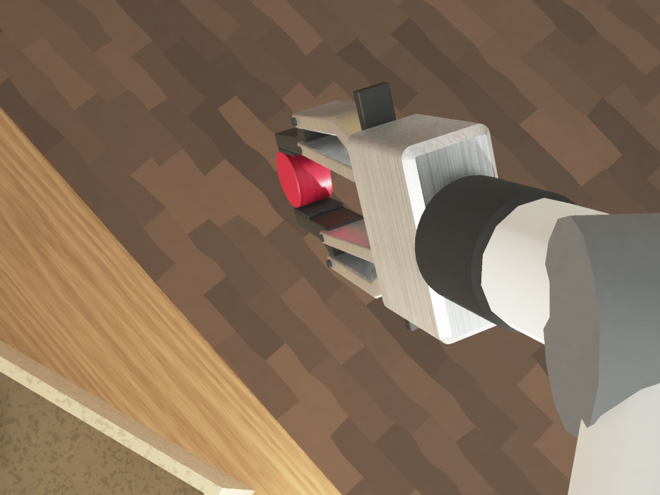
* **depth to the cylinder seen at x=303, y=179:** 51 centimeters
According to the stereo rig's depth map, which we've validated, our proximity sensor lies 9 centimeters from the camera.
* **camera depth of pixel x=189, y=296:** 166 centimeters
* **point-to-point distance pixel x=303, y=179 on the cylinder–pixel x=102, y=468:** 39 centimeters
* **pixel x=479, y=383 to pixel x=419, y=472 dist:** 19 centimeters
